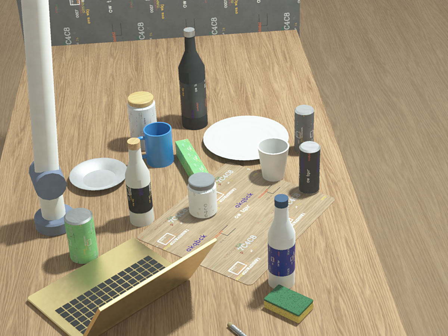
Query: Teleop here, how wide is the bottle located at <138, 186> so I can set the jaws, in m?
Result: The bottle located at <138, 186>: about 0.06 m.
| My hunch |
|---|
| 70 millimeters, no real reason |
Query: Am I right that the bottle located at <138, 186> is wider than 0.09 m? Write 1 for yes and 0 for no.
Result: 0
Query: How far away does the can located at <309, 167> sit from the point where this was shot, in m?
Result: Around 2.21 m.
